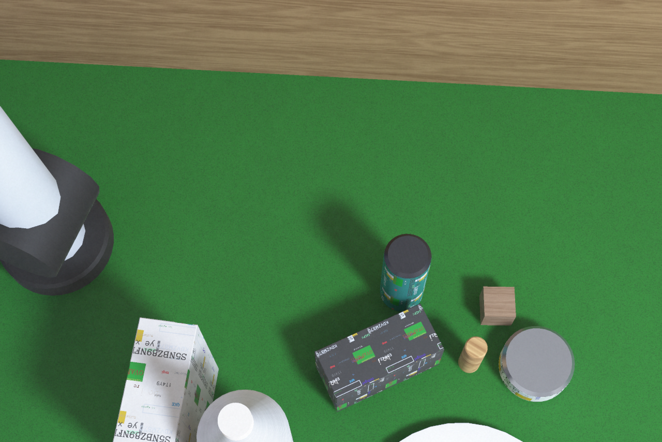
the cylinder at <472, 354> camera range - 1119 mm
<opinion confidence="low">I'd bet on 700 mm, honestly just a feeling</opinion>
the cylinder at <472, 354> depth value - 1119 mm
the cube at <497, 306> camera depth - 1177 mm
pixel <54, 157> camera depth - 1128 mm
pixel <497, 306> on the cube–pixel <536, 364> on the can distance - 81 mm
